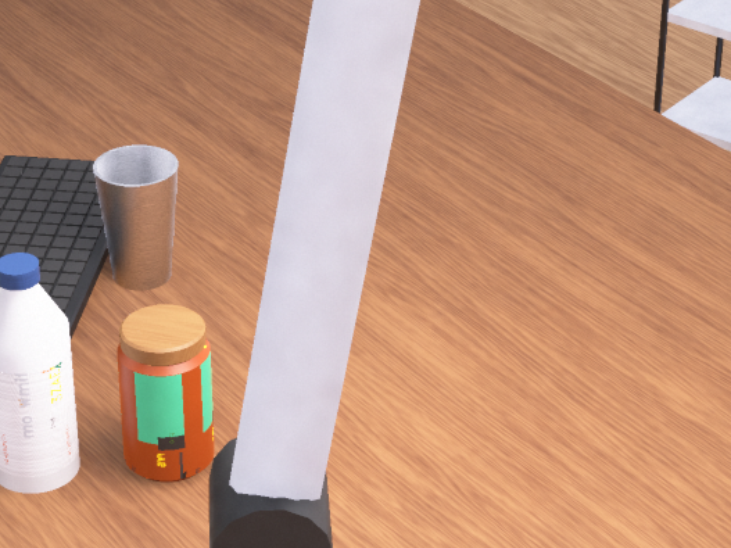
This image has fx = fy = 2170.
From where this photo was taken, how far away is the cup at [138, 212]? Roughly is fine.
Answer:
~1.8 meters.
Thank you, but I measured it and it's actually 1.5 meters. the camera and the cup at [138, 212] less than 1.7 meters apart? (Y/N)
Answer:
Y.
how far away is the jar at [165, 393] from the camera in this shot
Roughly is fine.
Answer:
~1.3 meters.
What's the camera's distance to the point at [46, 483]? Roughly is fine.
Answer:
~1.3 meters.
